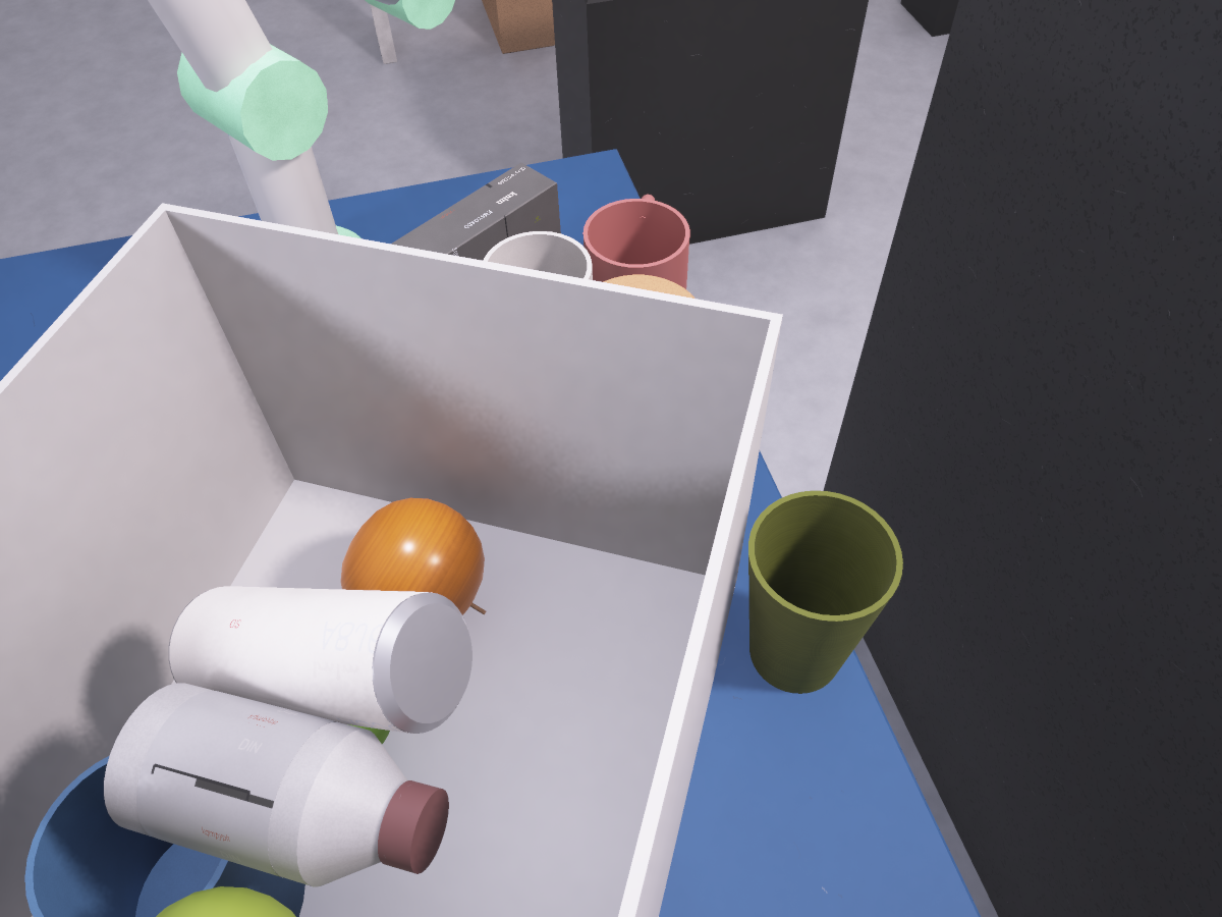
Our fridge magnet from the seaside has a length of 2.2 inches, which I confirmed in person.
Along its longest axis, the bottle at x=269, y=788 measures 5 inches.
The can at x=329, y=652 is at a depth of 13.9 inches.
